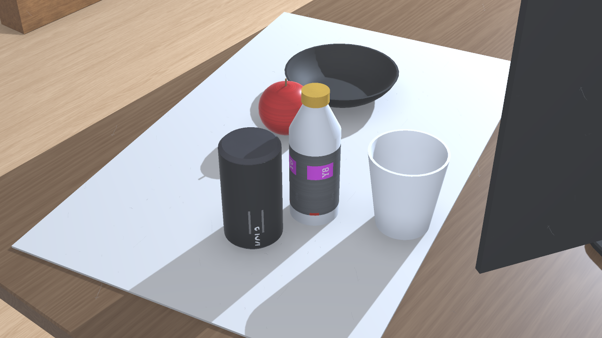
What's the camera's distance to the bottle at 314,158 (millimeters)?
Somewhere near 871 millimeters.

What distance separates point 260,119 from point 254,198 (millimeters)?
~237 millimeters

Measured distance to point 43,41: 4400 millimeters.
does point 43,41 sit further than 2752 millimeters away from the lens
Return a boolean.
true

